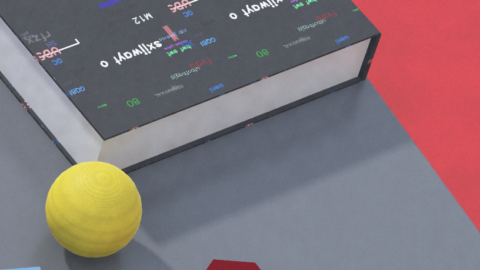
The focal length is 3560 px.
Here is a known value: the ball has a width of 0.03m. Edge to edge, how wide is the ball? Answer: 0.03m
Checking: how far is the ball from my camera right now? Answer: 1.11m
